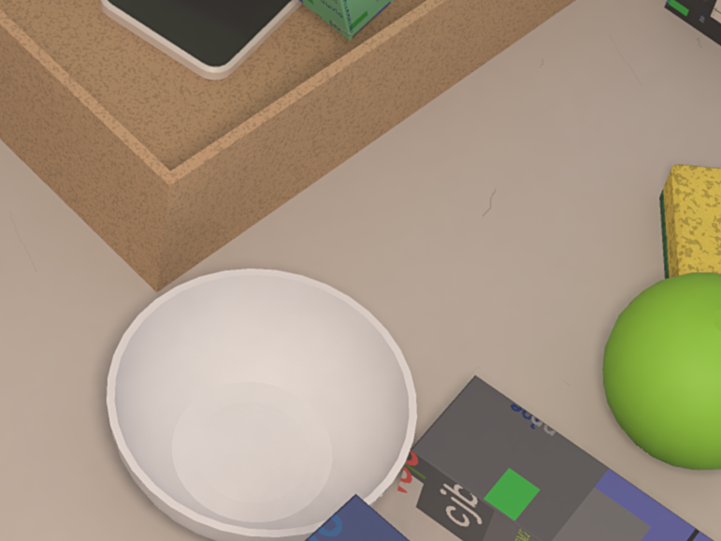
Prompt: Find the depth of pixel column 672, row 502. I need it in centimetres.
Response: 91.5

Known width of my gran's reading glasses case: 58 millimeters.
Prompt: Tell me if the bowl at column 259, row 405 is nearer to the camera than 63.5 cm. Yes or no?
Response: no

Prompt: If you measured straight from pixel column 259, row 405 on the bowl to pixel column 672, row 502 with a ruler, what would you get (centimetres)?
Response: 17.2

